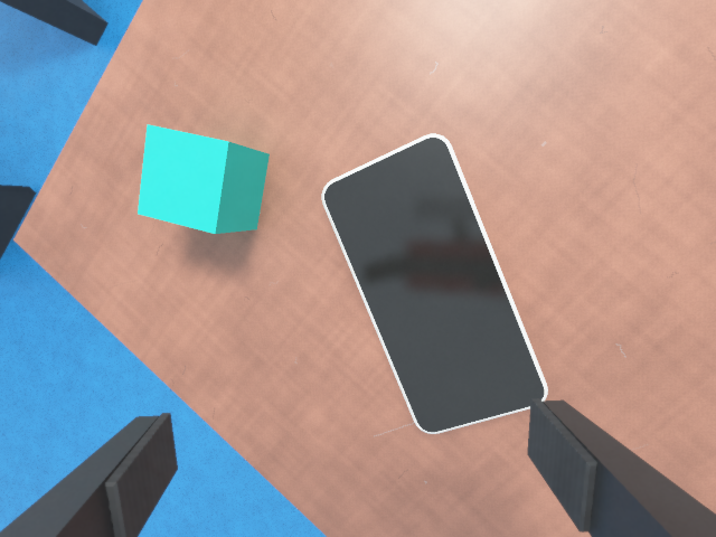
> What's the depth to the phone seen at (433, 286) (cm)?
20.3 cm
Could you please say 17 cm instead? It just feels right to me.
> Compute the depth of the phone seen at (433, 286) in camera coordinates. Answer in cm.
20.3 cm
